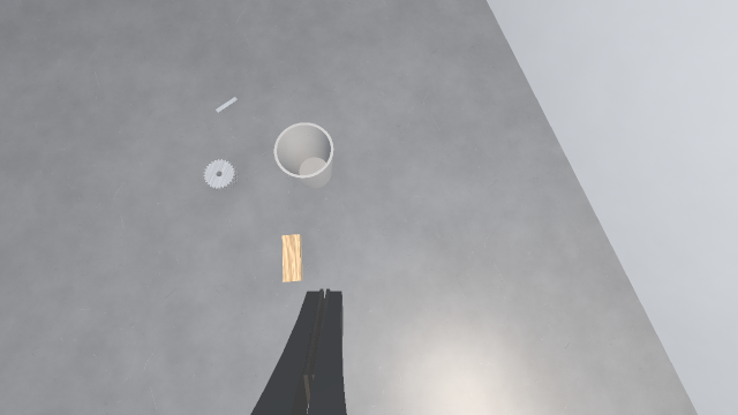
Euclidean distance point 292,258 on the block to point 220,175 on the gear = 15.2 cm
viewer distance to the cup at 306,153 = 39.4 cm
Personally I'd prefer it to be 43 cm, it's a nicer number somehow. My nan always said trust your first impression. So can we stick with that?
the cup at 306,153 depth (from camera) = 39.4 cm
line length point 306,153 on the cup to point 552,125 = 47.8 cm
